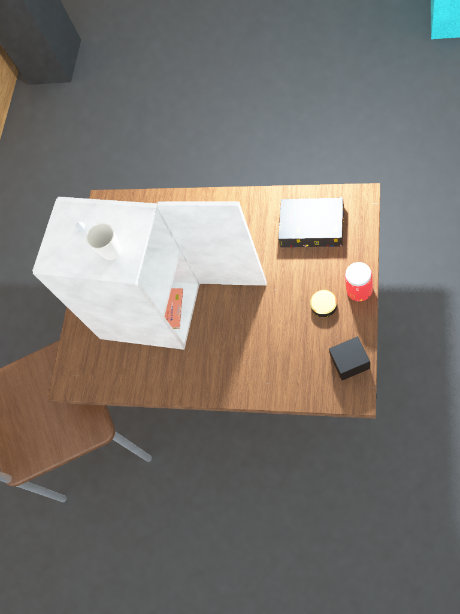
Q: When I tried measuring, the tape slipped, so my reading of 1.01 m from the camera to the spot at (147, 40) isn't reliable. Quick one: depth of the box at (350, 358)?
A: 2.08 m.
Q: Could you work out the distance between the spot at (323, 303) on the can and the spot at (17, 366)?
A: 1.15 m.
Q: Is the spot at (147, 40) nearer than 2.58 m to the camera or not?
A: No.
